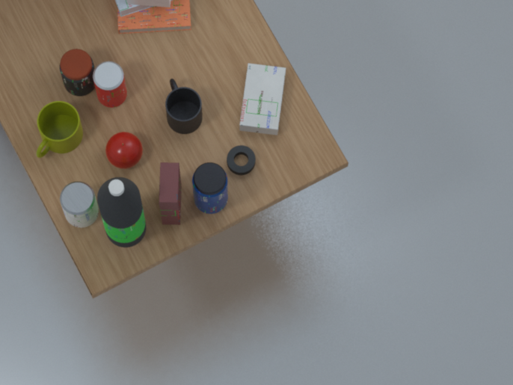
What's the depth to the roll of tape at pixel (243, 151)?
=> 3.67 m
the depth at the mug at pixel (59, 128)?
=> 3.7 m
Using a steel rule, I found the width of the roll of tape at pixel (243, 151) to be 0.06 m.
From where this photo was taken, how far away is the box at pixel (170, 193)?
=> 3.4 m
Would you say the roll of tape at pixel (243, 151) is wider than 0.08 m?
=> no
